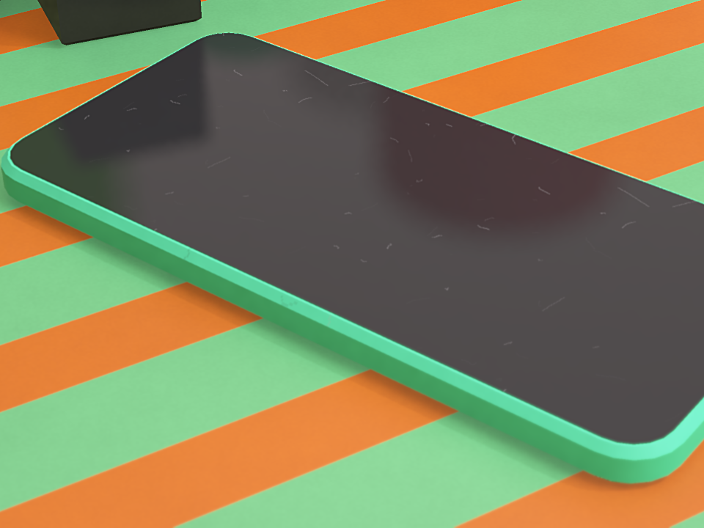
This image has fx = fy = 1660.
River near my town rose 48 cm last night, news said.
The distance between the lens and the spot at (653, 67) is 38 cm.
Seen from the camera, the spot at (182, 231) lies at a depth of 32 cm.
